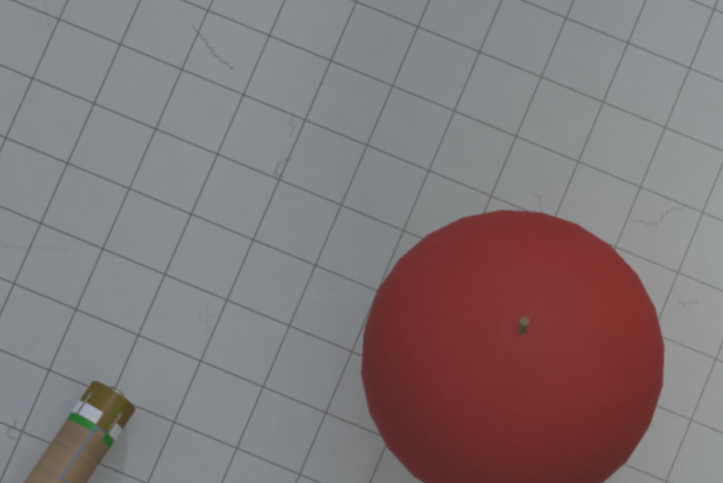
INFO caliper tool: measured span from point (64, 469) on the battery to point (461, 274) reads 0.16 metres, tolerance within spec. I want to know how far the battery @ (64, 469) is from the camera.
1.63 metres from the camera.
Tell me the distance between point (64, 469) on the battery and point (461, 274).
From what you told me, 0.16 metres.
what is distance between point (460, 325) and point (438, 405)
I get 0.03 metres.
